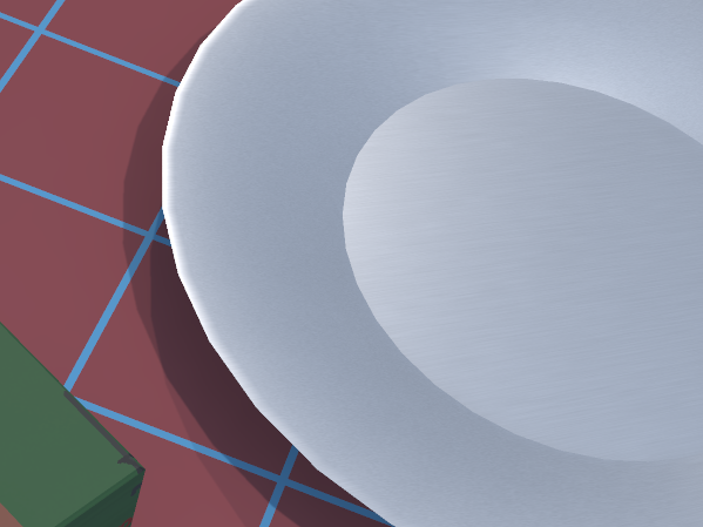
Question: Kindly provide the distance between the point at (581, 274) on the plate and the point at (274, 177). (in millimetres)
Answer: 83

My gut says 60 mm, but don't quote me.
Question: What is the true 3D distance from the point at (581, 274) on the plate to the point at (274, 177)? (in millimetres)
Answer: 83

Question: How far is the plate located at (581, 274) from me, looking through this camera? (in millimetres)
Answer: 421

